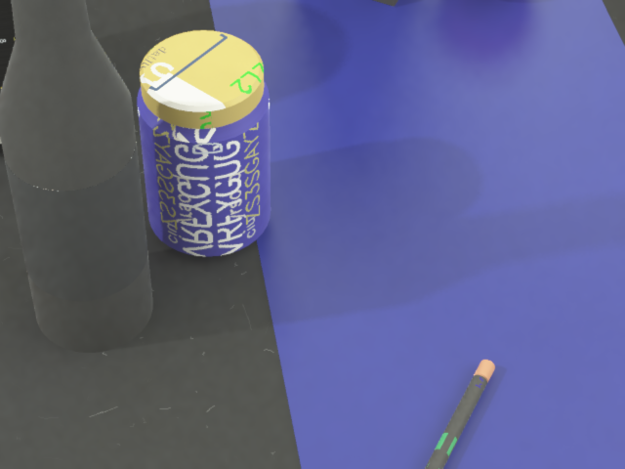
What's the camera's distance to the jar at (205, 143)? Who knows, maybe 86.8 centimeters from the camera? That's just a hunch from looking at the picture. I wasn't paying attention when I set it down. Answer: 69.9 centimeters.
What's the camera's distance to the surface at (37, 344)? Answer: 72.5 centimeters.
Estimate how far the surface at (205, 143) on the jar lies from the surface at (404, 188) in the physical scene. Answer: 14.8 centimeters.
